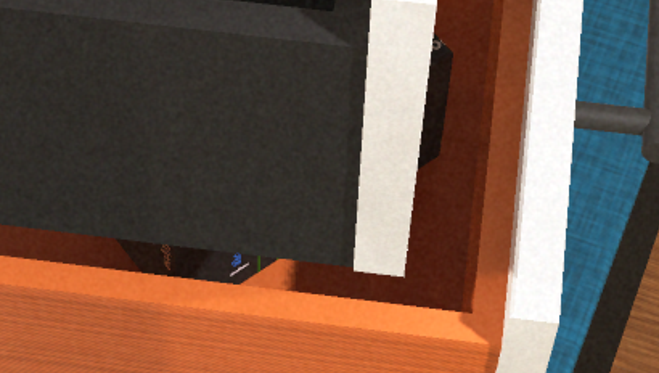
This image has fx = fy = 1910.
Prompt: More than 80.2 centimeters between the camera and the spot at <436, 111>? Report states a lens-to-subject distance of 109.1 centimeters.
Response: Yes.

